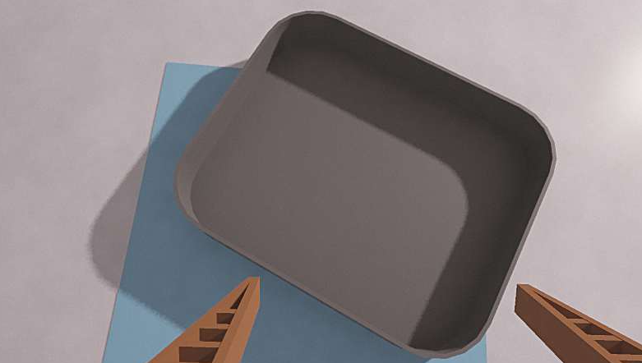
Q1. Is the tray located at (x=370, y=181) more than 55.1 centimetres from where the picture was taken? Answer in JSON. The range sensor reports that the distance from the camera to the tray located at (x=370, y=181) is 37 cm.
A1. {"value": false}

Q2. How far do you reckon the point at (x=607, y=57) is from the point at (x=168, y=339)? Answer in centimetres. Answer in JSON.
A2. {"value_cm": 48.2}

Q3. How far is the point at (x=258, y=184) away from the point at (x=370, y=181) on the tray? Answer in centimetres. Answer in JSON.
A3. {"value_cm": 9.8}

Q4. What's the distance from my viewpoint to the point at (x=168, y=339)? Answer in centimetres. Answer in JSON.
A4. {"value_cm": 32.9}

